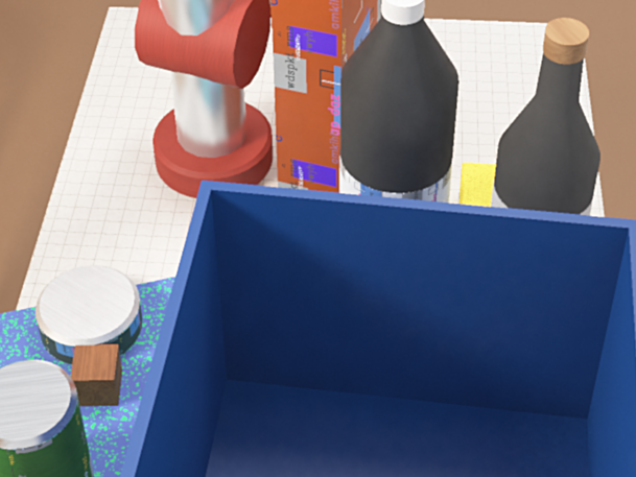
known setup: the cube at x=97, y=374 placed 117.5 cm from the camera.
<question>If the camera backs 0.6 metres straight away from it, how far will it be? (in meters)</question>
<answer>That comes to 1.775 metres.</answer>
